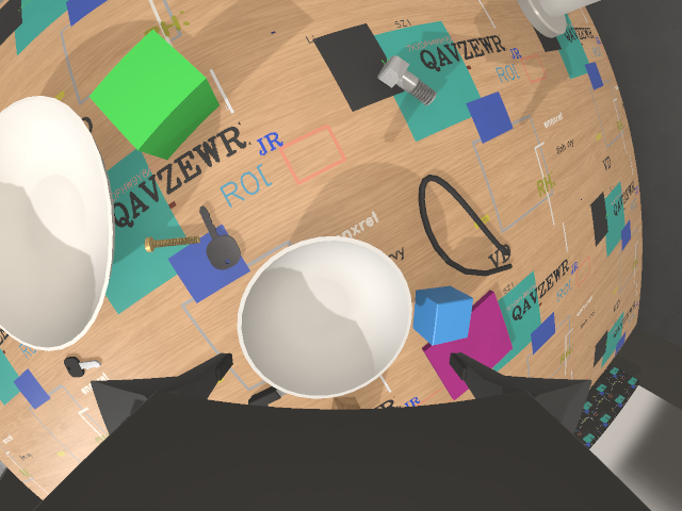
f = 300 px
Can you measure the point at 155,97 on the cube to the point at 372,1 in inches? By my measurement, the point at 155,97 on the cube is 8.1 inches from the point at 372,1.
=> 8.1 inches.
